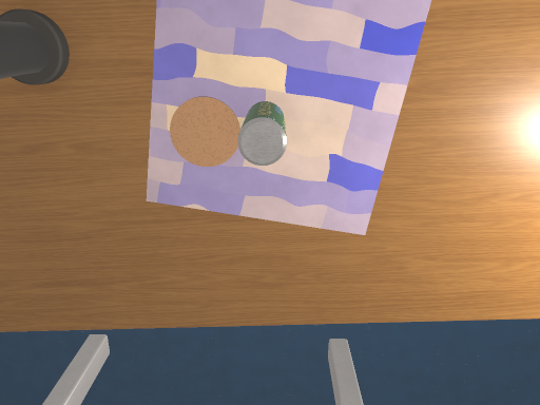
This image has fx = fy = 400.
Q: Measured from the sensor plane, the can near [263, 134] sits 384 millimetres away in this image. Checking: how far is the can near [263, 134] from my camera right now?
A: 384 millimetres.
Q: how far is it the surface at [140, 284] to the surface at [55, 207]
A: 160 millimetres.
